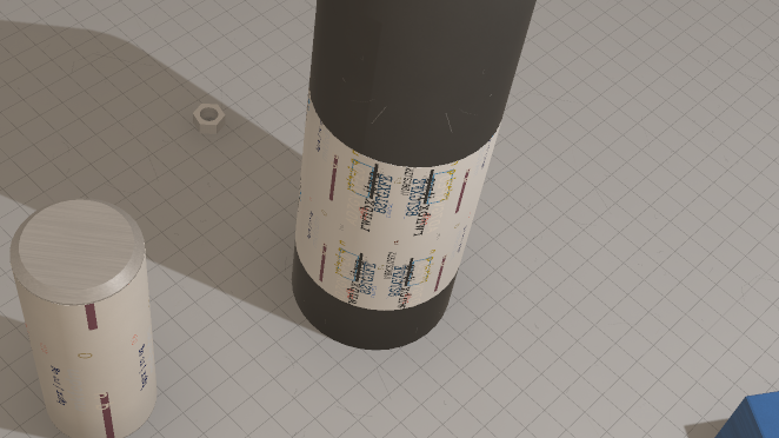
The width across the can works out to 51mm.
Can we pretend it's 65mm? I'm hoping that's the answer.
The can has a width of 51mm.
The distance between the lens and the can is 487mm.
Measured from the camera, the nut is 708mm away.
